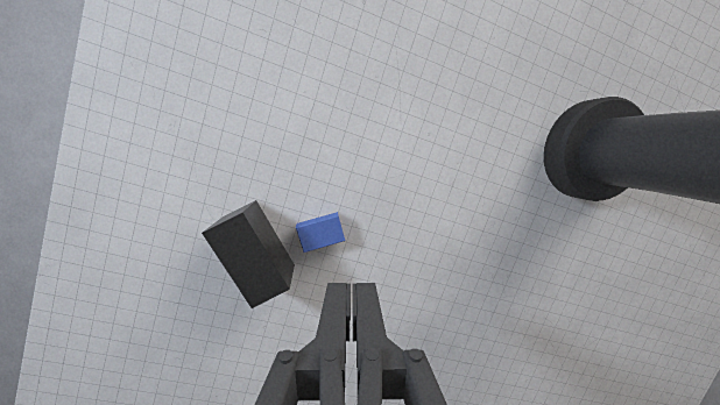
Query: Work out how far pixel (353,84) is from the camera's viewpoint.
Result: 23 cm
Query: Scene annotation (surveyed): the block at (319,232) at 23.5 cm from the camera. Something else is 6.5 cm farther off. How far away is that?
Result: 30 cm
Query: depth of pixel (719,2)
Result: 25.8 cm
